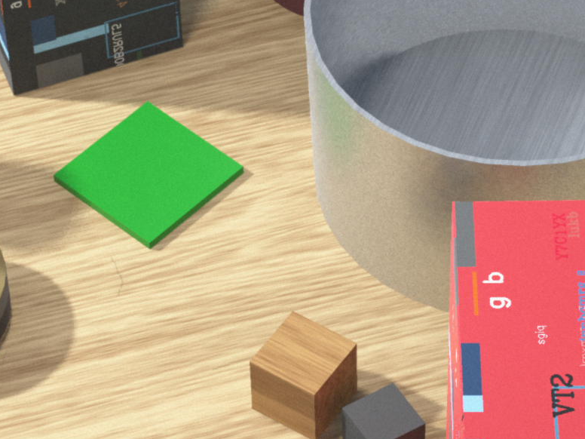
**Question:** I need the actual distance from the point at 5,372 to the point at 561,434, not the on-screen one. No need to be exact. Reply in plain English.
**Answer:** Estimated: 14 inches.

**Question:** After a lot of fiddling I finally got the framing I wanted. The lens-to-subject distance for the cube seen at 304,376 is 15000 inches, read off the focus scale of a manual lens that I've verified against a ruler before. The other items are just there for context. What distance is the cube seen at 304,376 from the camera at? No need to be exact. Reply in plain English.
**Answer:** Roughly 55 inches. The 15000 inches figure must have the wrong number or unit.

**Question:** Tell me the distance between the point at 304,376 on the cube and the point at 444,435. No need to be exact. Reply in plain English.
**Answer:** approx 3 inches

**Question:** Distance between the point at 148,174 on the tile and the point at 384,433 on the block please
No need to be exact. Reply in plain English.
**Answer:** Around 8 inches, point to point.

